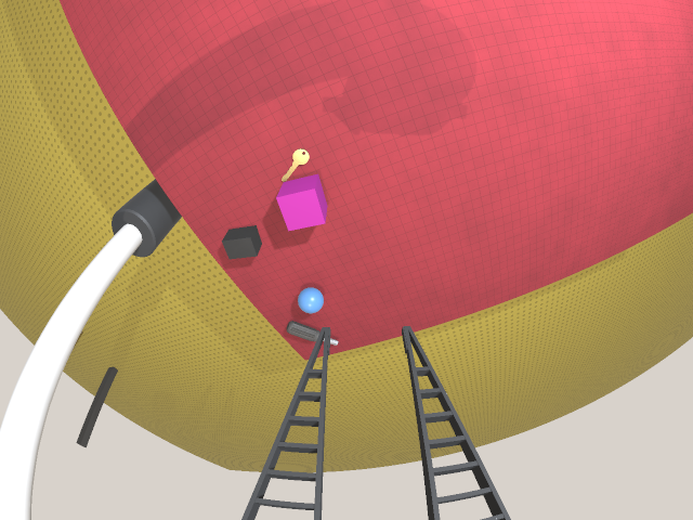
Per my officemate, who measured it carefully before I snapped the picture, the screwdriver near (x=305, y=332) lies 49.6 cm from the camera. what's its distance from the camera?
49.6 cm.
